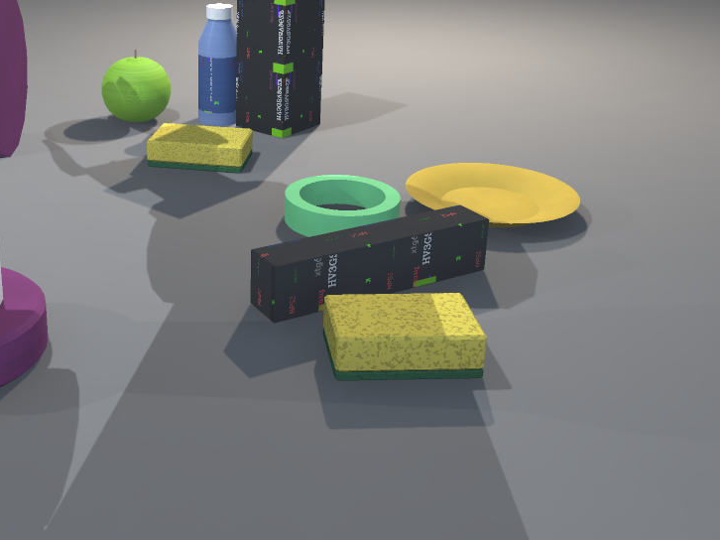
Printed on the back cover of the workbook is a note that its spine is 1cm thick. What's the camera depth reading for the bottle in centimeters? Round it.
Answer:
roughly 111cm
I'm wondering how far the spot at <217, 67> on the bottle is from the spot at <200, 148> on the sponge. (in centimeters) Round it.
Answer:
roughly 16cm
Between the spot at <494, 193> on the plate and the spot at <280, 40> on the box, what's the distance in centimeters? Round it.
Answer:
roughly 29cm
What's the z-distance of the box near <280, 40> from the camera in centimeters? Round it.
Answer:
roughly 106cm
